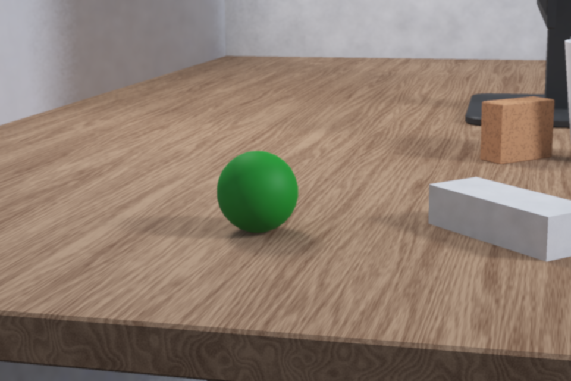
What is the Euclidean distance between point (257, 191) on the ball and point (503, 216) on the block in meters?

approx. 0.162 meters

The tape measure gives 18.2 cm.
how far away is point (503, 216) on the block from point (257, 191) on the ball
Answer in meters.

0.182 meters

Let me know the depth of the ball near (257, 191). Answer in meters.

approx. 0.781 meters

